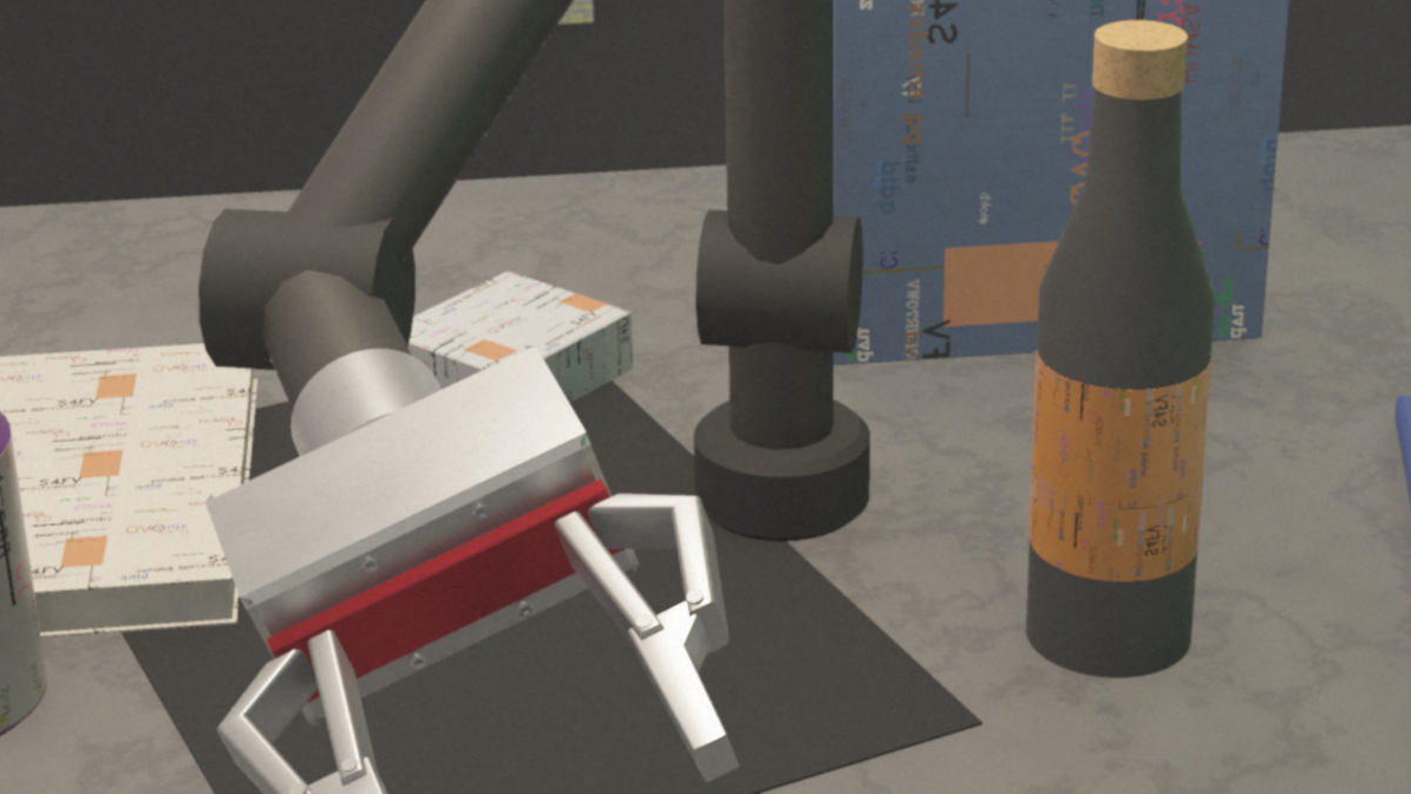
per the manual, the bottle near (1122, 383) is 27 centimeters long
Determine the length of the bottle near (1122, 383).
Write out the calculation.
Physical size ≈ 27.0 cm (given)
No estimate is needed, so the answer is 27.0 cm.
